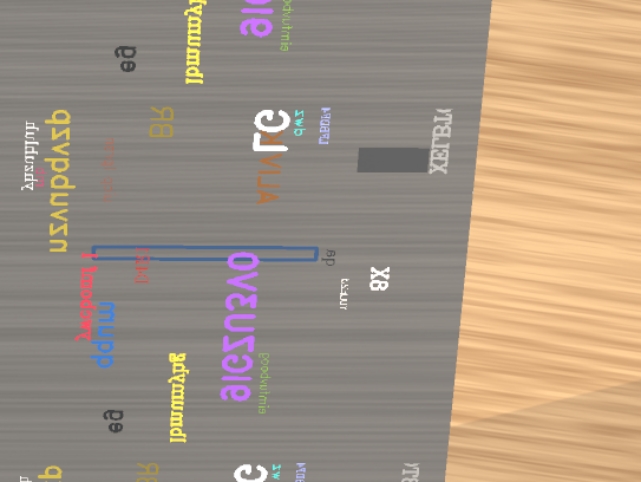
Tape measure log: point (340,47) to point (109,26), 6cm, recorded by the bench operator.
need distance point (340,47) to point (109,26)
6cm

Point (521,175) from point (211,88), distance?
43cm

